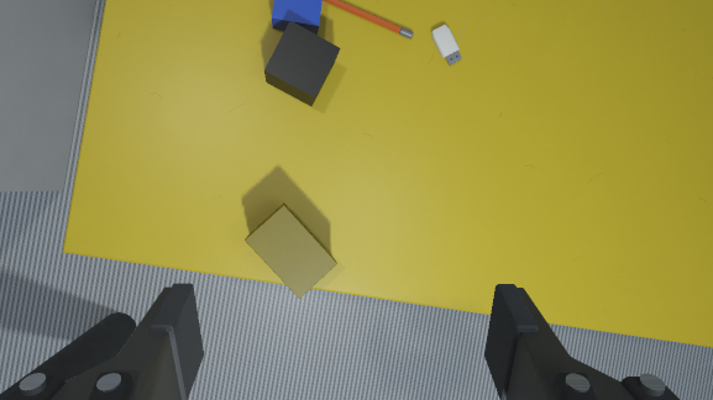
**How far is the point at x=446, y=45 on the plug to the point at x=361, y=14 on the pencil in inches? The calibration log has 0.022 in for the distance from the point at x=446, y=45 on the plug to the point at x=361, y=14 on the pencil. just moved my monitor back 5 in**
That 0.022 in doesn't fit this picture. I'd estimate 3.4 in.

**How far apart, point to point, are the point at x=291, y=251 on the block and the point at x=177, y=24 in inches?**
Around 9.1 in.

